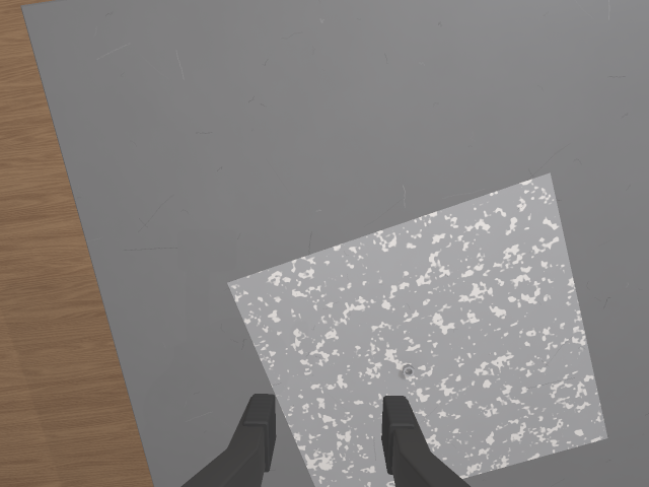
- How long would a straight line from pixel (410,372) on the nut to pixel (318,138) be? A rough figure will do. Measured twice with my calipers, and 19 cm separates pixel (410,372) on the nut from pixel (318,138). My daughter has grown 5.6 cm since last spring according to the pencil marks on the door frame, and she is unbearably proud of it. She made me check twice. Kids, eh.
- 19 cm
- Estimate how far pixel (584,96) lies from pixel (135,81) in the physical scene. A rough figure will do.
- 30 cm
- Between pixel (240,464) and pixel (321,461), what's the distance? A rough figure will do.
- 27 cm
